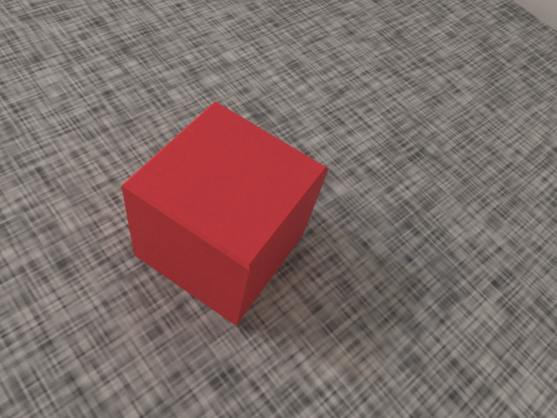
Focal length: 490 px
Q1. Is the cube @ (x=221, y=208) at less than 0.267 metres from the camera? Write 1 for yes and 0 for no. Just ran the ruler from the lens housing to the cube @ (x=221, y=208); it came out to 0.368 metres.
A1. 0

